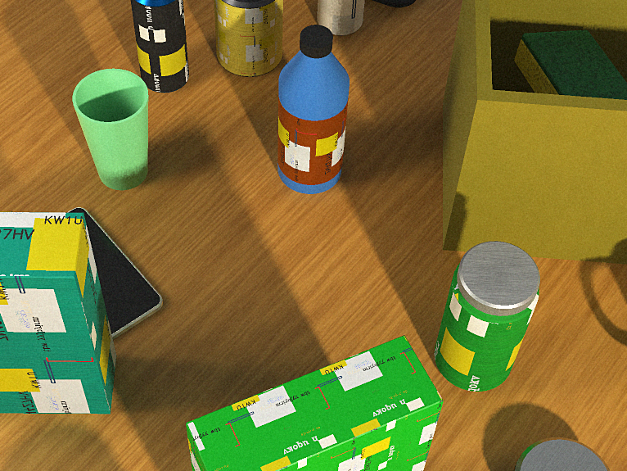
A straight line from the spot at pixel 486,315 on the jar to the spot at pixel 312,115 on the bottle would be 26.4 cm long.
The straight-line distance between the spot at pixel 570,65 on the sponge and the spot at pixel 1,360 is 57.7 cm.
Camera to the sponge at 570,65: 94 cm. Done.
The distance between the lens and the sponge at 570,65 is 94 cm.
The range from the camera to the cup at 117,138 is 95.2 cm.
